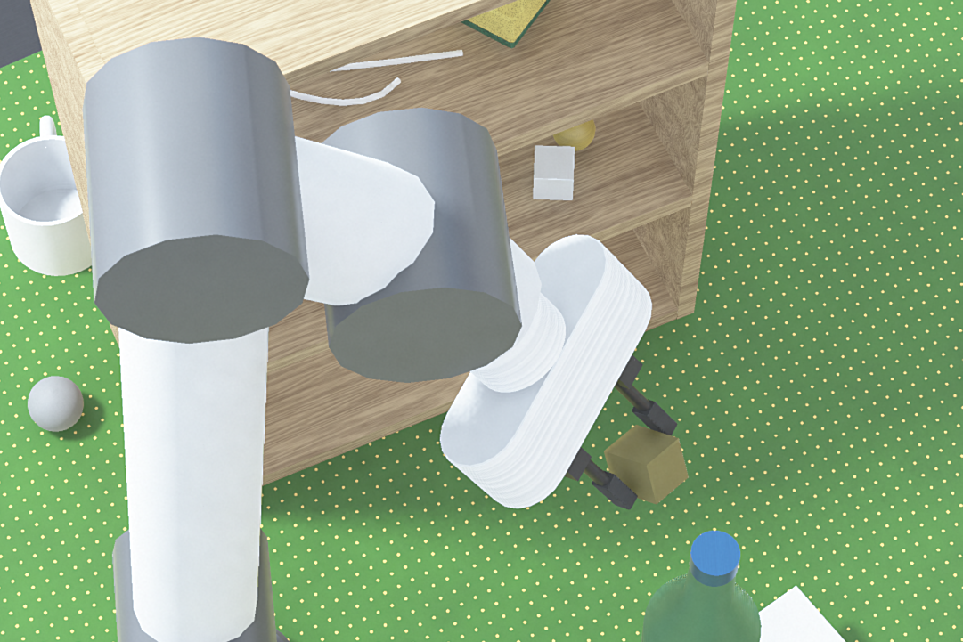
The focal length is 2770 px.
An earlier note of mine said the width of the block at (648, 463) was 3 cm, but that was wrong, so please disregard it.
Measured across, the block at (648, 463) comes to 4 cm.
